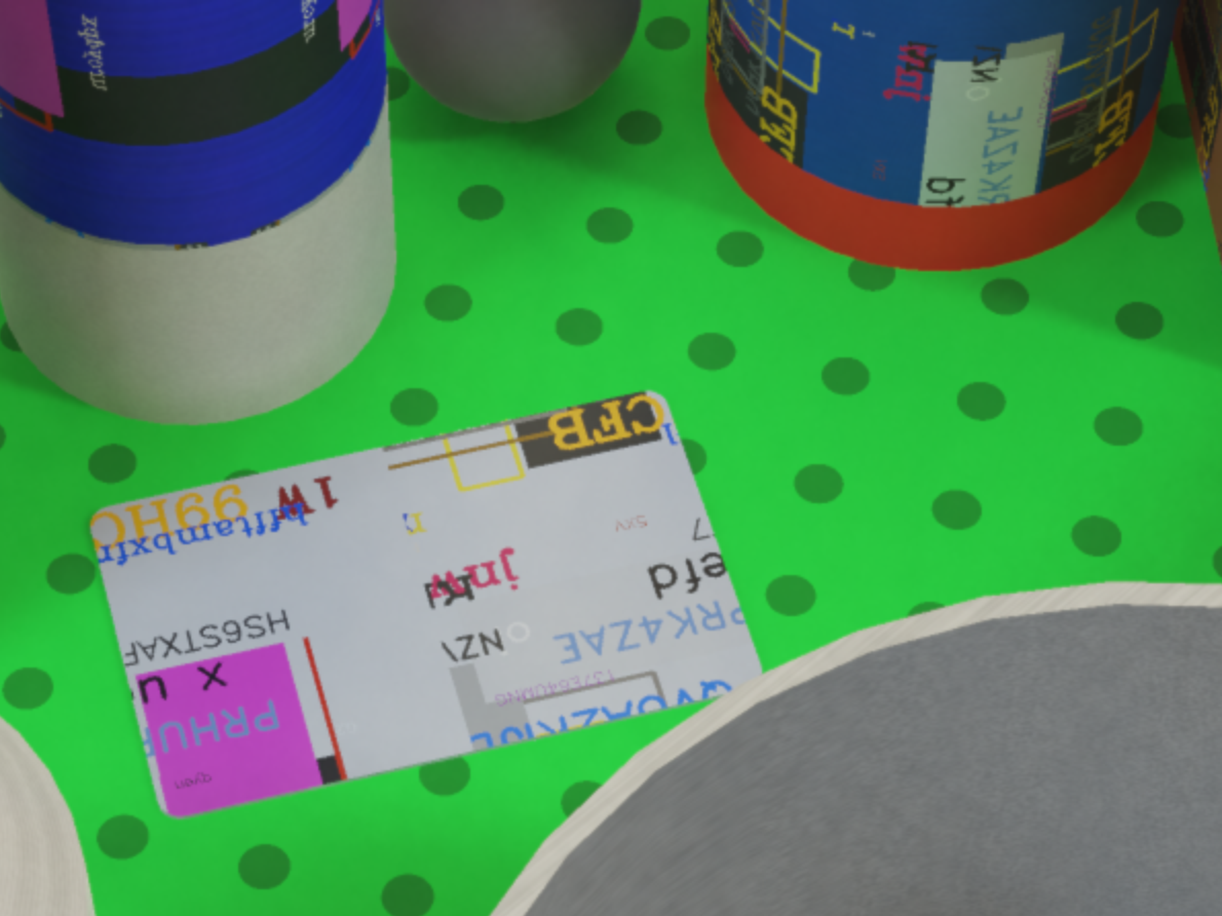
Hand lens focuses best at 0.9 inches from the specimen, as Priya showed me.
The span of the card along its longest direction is 3.4 inches.
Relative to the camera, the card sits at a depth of 21.7 inches.
